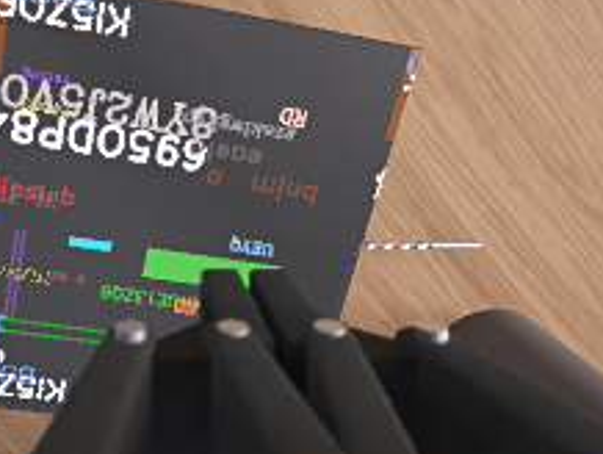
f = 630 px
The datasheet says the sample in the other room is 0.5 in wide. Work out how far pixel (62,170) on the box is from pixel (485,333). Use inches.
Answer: Somewhere around 8.2 in.
